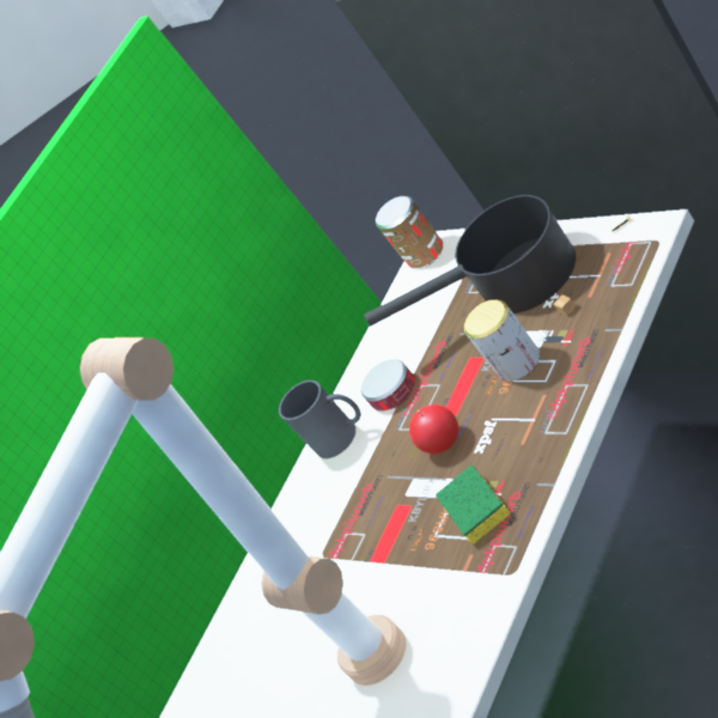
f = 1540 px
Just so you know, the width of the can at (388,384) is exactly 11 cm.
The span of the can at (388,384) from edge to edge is 11 cm.
